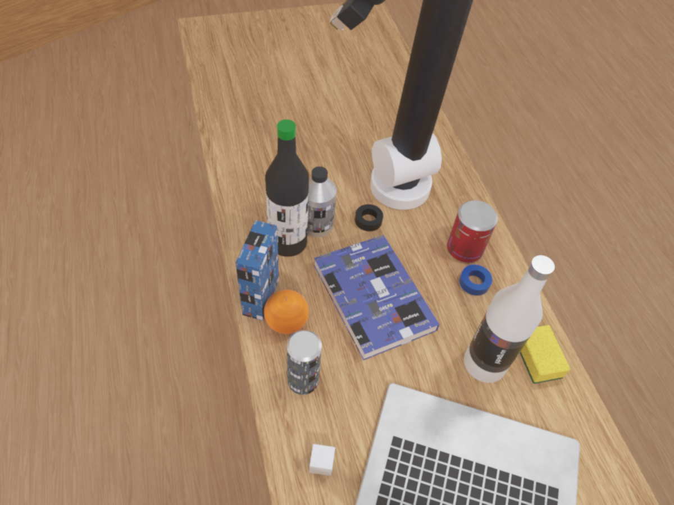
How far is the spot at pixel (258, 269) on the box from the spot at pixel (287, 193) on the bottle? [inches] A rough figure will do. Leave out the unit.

6

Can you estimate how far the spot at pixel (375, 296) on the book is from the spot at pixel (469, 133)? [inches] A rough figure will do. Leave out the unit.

61

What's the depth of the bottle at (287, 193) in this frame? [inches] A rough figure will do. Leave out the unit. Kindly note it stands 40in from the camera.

40

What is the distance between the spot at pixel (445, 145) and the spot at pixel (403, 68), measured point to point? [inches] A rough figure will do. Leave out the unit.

12

